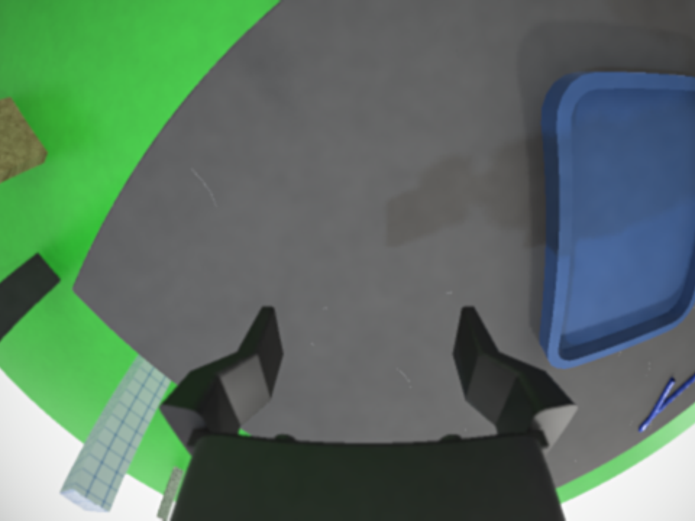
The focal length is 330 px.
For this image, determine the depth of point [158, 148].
about 14.1 cm
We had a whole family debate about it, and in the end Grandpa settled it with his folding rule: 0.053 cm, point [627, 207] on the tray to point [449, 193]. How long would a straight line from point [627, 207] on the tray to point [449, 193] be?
It looks closer to 10.6 cm, so I'd double-check that 0.053 cm.
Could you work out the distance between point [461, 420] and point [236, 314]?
about 18.3 cm
